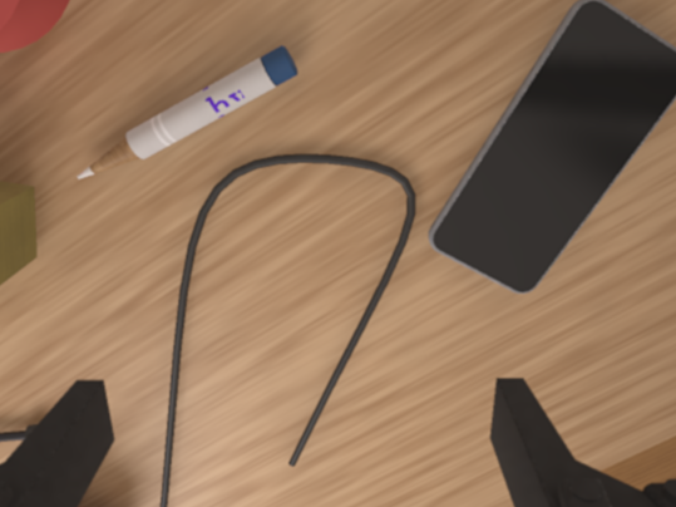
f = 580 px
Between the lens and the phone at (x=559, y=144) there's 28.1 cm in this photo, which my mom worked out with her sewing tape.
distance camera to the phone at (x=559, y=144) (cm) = 28.1
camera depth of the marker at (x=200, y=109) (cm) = 27.1
